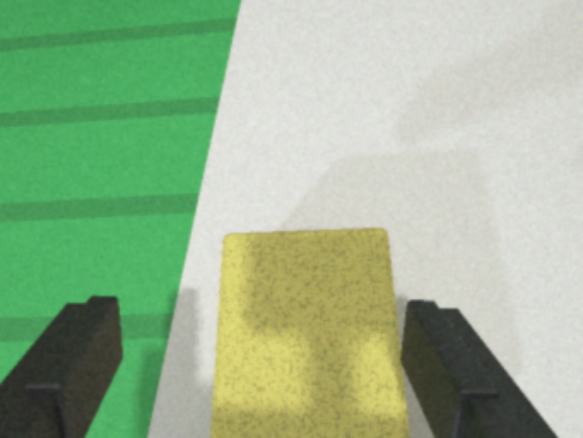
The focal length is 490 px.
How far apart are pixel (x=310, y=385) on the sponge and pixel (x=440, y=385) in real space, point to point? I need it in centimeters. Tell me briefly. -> Around 5.8 centimeters, point to point.
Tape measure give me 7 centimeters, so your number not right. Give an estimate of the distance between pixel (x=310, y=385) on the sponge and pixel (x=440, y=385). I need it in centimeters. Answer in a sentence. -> It comes to 7 centimeters.
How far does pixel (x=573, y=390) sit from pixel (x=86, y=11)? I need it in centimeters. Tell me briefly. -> Straight line: 36.9 centimeters.
